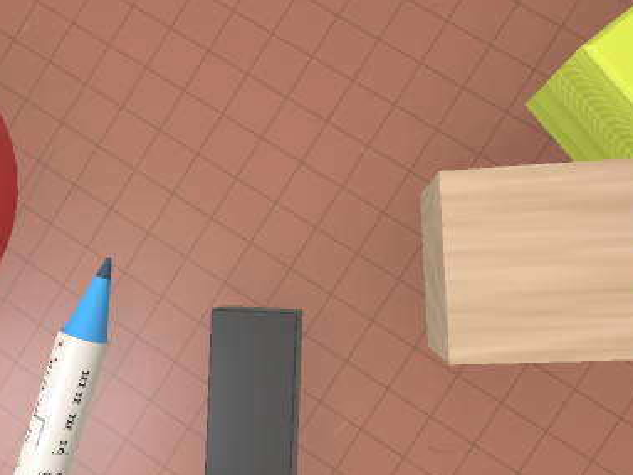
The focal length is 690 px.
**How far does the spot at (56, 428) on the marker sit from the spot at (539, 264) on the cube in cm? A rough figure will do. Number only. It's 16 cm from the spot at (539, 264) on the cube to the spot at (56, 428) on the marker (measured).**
16

